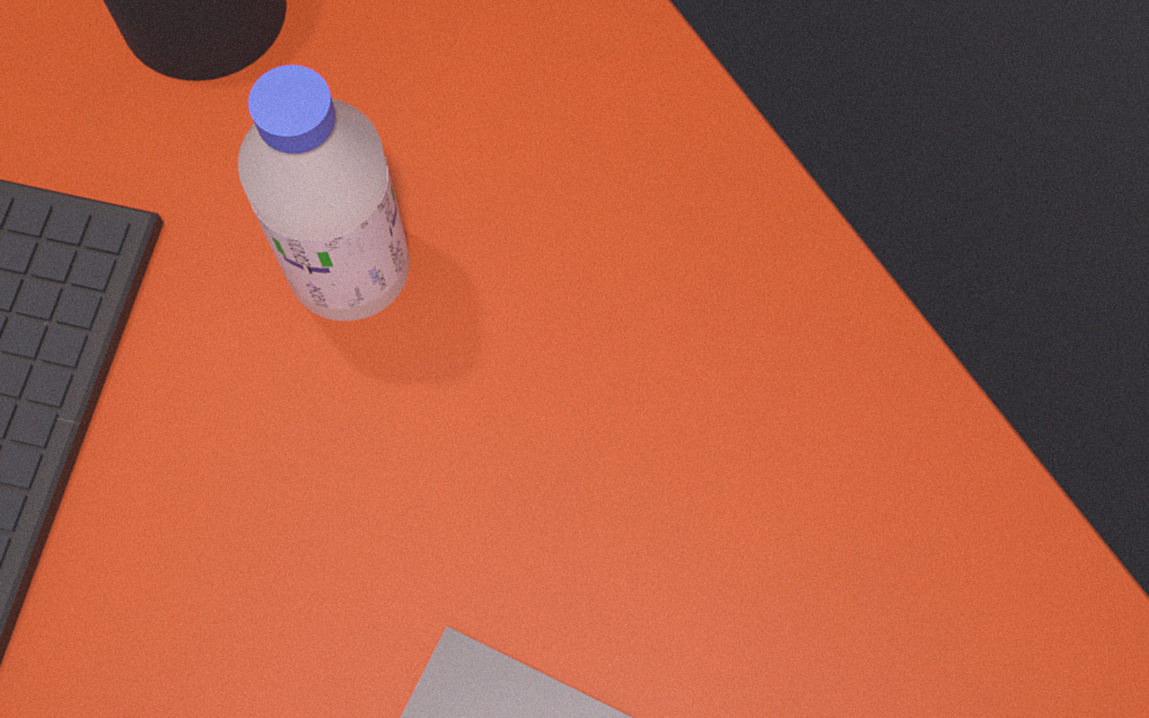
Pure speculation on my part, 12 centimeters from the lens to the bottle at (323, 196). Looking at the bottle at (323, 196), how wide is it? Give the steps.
Depth ≈ 52.7 cm
Edge pixels: (259, 221), (386, 162)
Size in pixels = √((386 − 259)² + (221 − 162)²) = 140 px
Focal length ≈ 1320 px
Actual size = depth × size in pixels / focal length = 52.7 × 140 / 1320 = 5.6 cm
